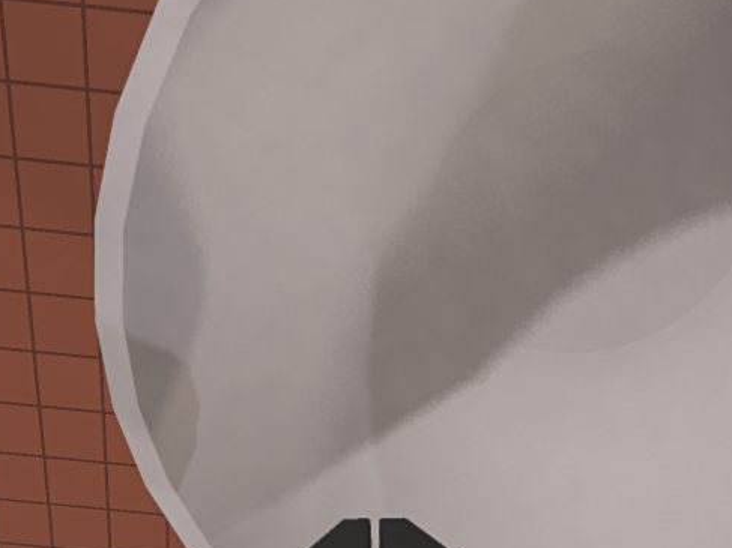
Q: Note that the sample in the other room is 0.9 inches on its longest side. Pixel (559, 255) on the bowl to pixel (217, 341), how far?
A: ~2.4 inches
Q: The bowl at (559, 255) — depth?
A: That's 4.8 inches.
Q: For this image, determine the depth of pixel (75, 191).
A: Estimated at 4.7 inches.
